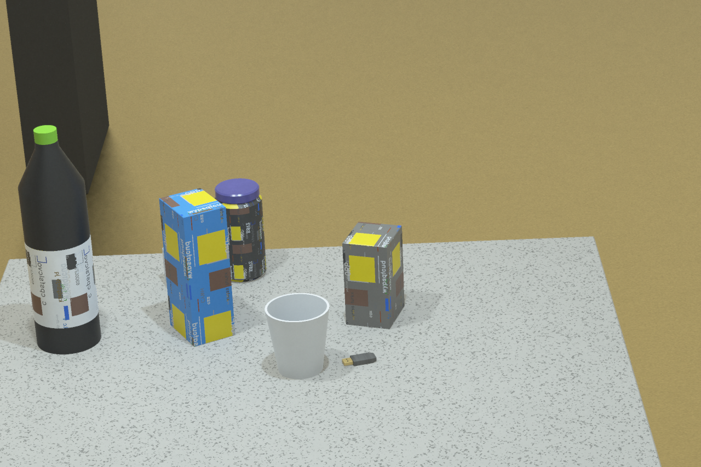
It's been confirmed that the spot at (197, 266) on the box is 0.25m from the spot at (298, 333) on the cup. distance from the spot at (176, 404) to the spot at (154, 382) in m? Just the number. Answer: 0.09
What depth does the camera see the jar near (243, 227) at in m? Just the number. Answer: 3.65
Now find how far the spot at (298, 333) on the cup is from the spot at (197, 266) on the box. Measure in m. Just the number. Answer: 0.25
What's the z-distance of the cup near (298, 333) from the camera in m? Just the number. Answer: 3.28
